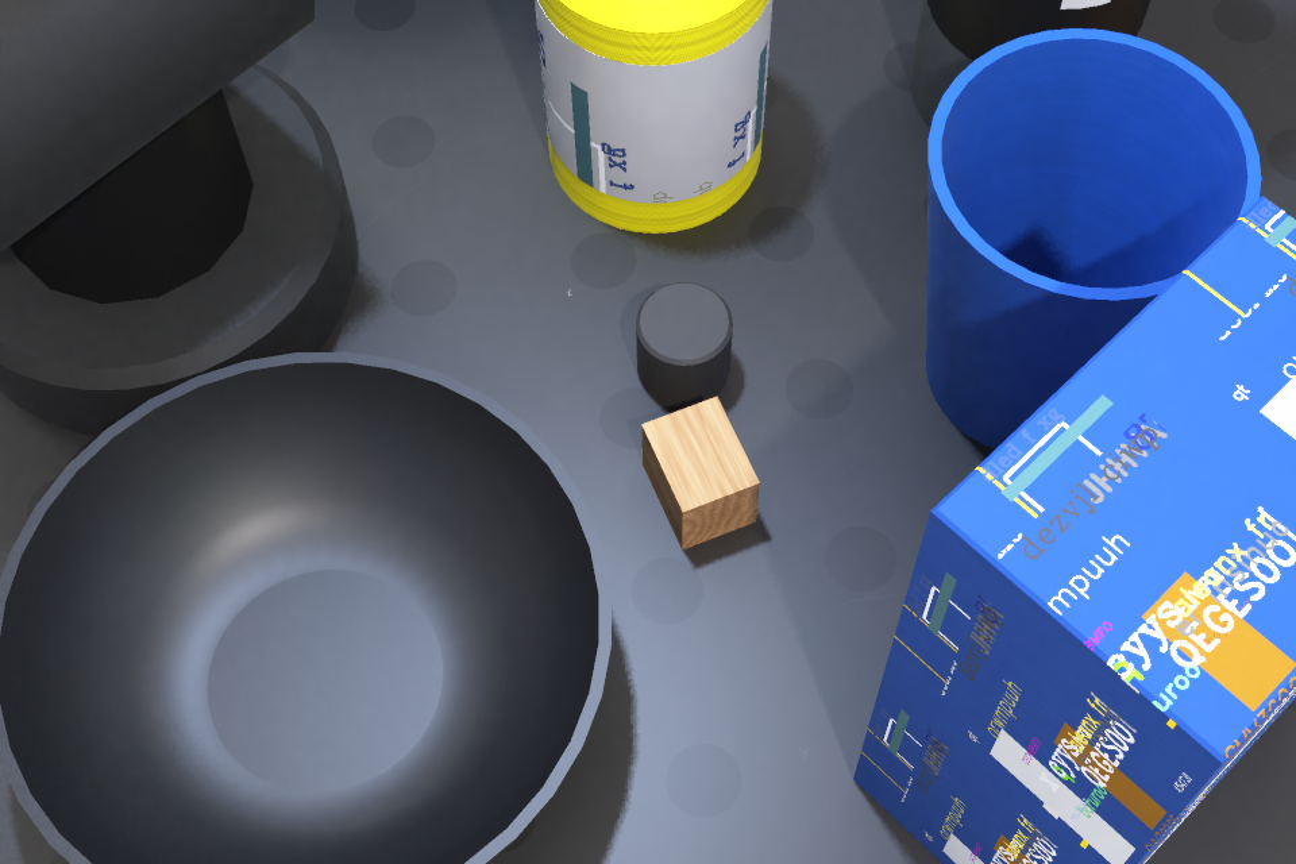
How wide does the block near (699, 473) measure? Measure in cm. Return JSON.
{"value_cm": 2.4}

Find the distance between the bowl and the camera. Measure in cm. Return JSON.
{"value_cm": 47.7}

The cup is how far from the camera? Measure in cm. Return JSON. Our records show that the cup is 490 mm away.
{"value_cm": 49}

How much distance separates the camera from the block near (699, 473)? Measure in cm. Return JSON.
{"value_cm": 47.4}

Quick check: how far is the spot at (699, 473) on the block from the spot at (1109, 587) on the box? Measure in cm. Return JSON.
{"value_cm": 17.1}

